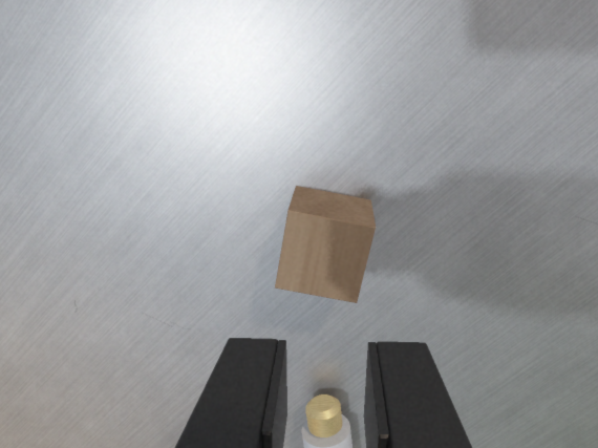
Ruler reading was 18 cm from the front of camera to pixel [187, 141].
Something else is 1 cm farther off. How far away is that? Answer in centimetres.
19 cm.

